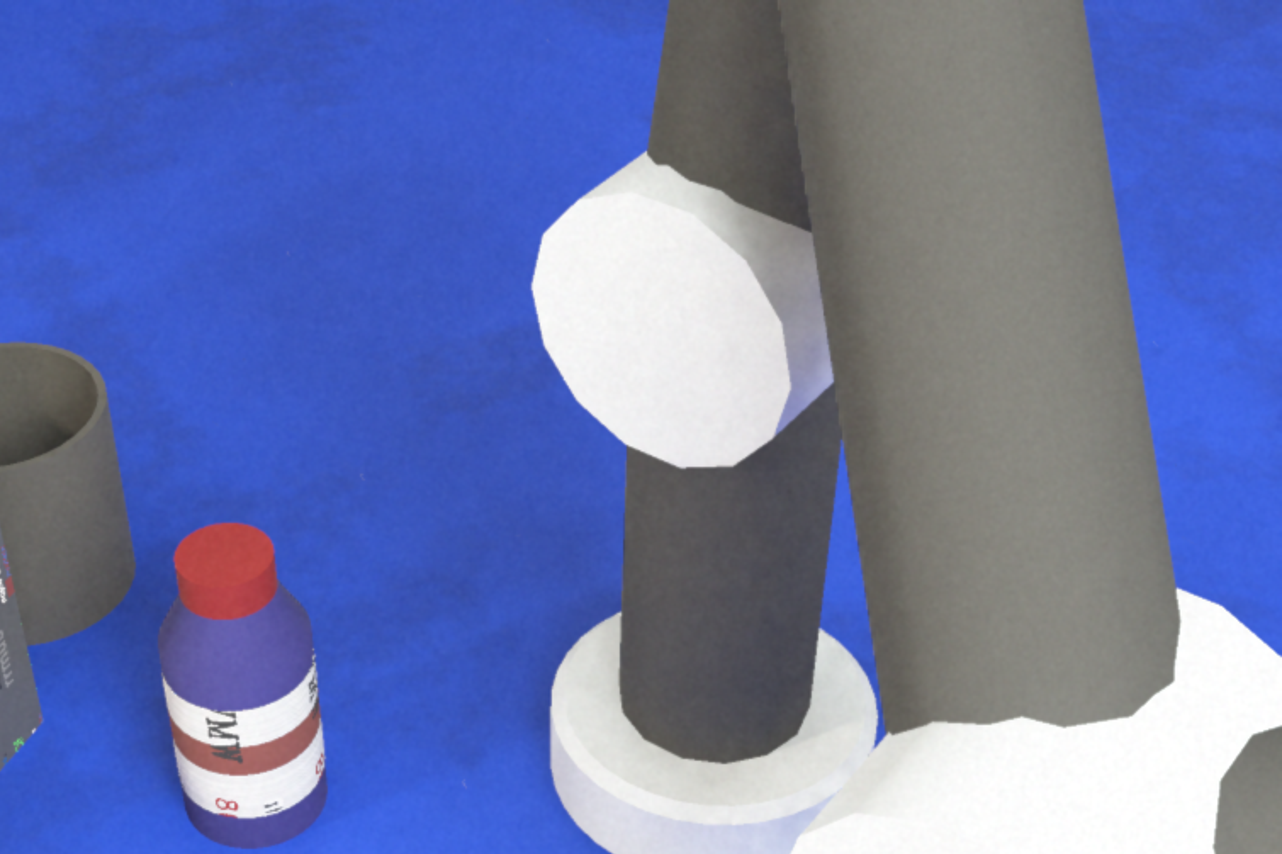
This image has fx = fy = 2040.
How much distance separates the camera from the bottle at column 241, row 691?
61.7 cm

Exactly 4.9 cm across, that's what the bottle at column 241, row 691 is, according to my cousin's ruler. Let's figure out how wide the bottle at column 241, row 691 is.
4.9 cm

